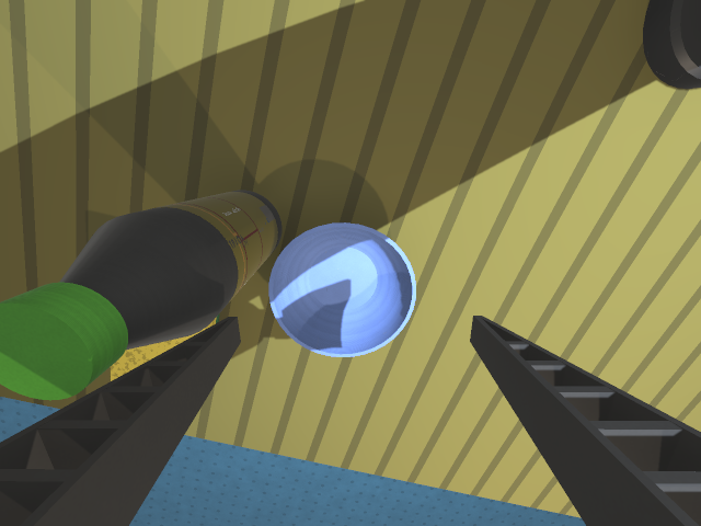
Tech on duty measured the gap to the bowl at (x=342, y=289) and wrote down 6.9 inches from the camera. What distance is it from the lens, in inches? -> 6.9 inches
